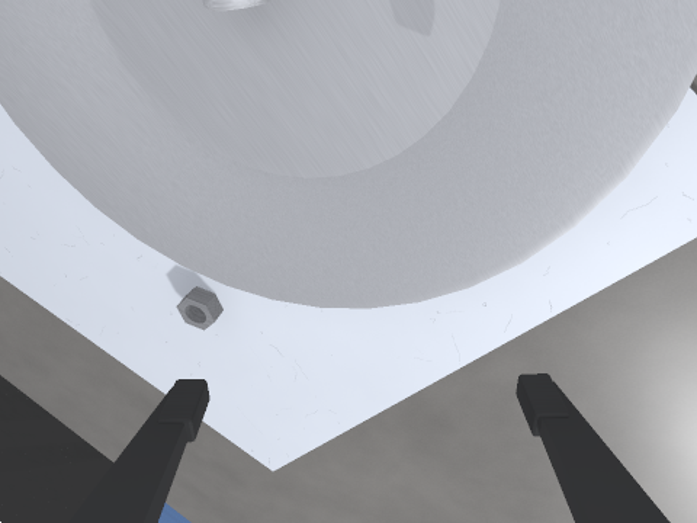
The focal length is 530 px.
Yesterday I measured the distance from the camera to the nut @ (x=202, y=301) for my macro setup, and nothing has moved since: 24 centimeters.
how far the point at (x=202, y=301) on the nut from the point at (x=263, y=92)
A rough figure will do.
11 centimeters
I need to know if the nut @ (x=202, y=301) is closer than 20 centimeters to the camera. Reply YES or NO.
NO
